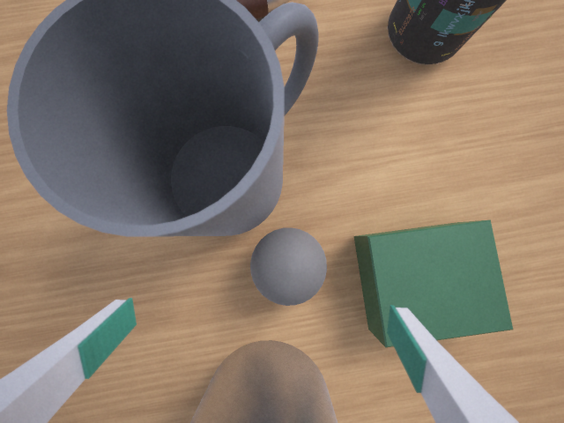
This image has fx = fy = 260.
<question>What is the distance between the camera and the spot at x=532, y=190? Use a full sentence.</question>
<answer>Seen from the camera, the spot at x=532, y=190 lies at a depth of 6.8 inches.</answer>
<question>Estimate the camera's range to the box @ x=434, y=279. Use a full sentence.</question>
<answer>The box @ x=434, y=279 is at a depth of 5.5 inches.</answer>
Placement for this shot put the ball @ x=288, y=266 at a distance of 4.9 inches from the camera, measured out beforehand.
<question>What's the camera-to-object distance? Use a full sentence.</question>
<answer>The ball @ x=288, y=266 is at a depth of 4.9 inches.</answer>
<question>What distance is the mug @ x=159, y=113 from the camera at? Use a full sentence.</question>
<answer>The distance between the lens and the mug @ x=159, y=113 is 5.1 inches.</answer>
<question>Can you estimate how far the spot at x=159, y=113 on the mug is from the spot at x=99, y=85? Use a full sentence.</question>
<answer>The Euclidean distance from the spot at x=159, y=113 on the mug to the spot at x=99, y=85 measures 1.4 inches.</answer>
